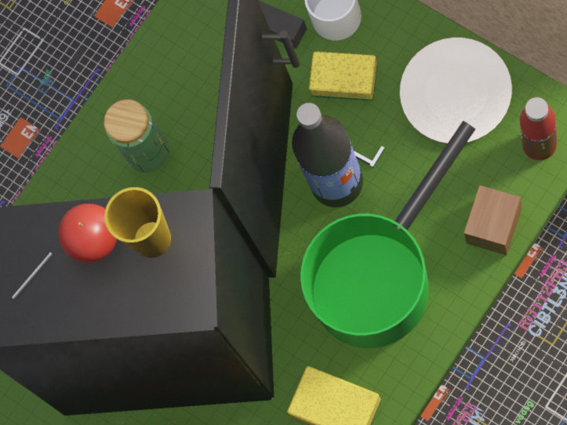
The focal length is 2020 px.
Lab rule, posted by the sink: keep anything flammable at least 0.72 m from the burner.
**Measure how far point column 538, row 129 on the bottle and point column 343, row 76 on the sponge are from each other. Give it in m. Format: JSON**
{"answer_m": 0.32}

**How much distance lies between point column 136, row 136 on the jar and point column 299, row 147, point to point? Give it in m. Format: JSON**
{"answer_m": 0.25}

